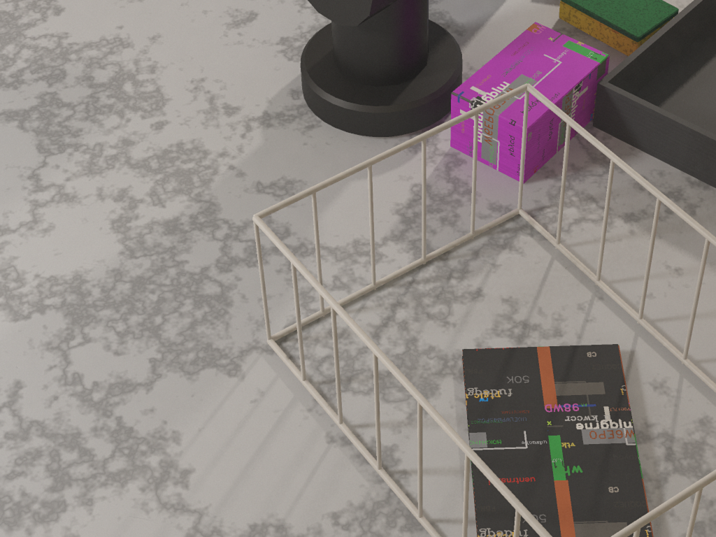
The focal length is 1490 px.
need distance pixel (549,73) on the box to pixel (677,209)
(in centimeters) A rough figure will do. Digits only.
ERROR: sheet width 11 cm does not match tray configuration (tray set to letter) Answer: 26
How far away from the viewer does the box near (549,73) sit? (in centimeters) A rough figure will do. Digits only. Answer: 125
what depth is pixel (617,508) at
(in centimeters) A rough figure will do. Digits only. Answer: 101
